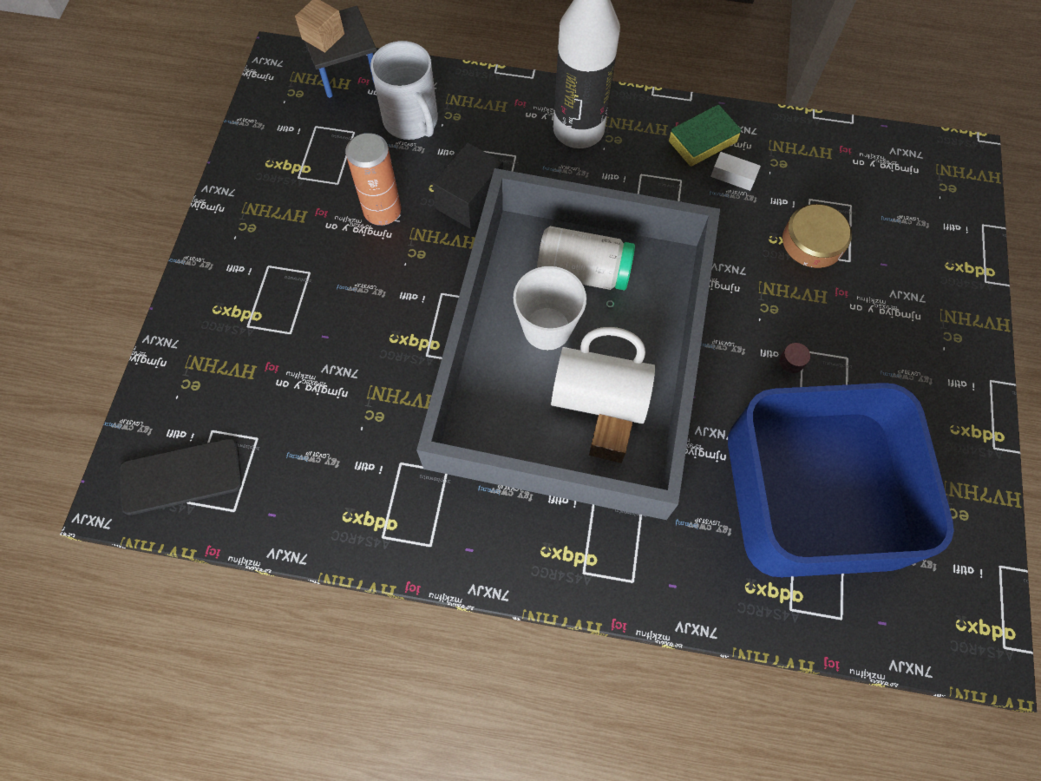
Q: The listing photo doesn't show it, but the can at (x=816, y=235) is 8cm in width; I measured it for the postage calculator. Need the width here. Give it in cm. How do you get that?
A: Real size = 8.0 cm (as stated)
No estimate is needed, so the answer is 8.0 cm.
